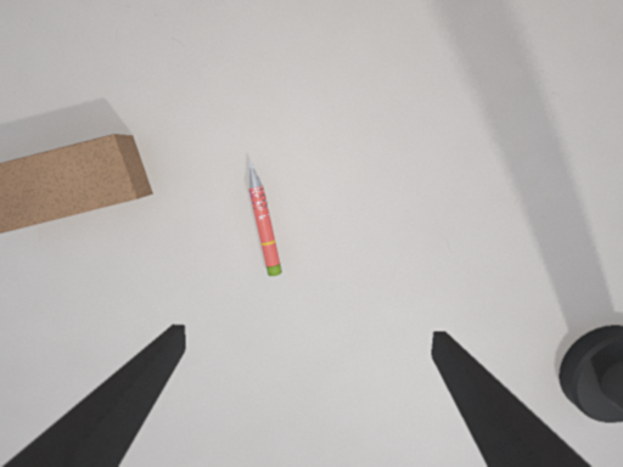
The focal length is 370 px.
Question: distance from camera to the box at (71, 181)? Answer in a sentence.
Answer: The distance between the lens and the box at (71, 181) is 0.26 m.

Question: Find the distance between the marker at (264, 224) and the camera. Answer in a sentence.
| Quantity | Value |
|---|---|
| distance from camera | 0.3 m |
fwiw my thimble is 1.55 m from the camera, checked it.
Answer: The camera sees the marker at (264, 224) at a depth of 0.3 m.

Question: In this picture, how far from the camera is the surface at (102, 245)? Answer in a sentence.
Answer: Seen from the camera, the surface at (102, 245) lies at a depth of 0.31 m.

